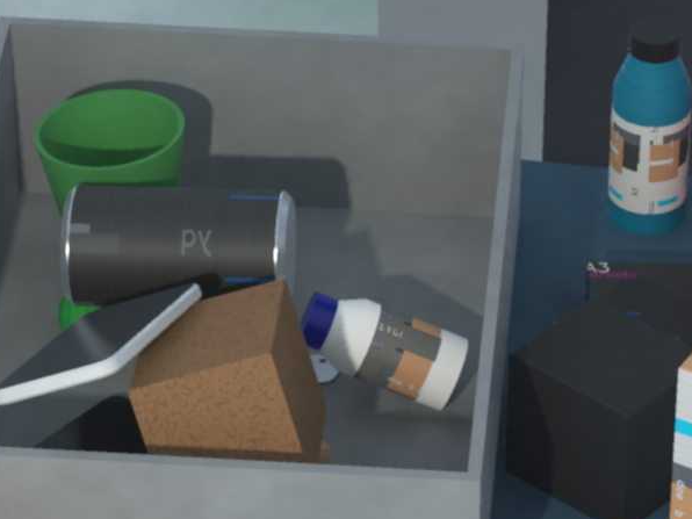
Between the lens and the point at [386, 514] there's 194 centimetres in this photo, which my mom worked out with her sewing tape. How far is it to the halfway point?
97 centimetres

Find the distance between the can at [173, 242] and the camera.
About 210 centimetres

